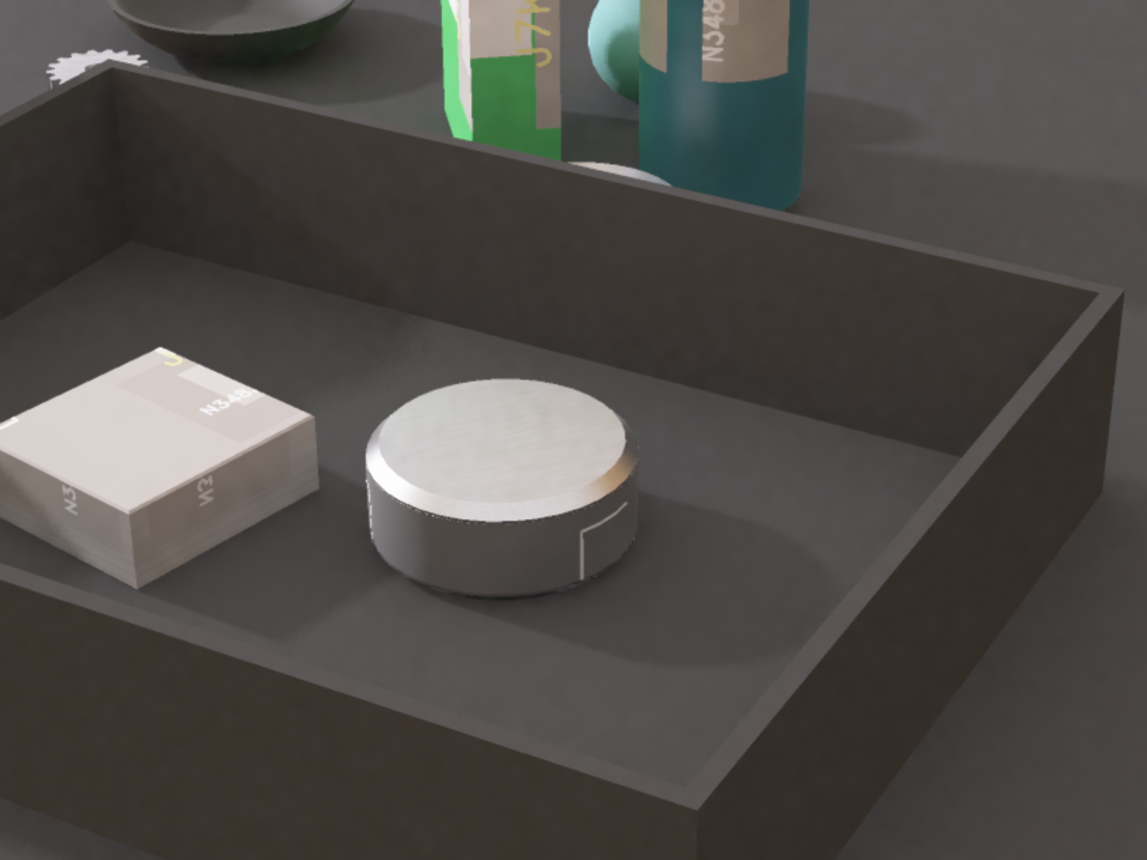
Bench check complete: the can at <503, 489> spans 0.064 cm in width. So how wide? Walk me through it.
0.064 cm can't be right, so I'll go by the picture.
Depth: about 80.4 cm
Endpoints: (368, 489), (636, 489)
Size in pixels = 636 - 368 = 268 px
Focal length: about 2620 px
Real size = depth * size in pixels / focal length = 80.4 * 268 / 2620 = 8.2 cm
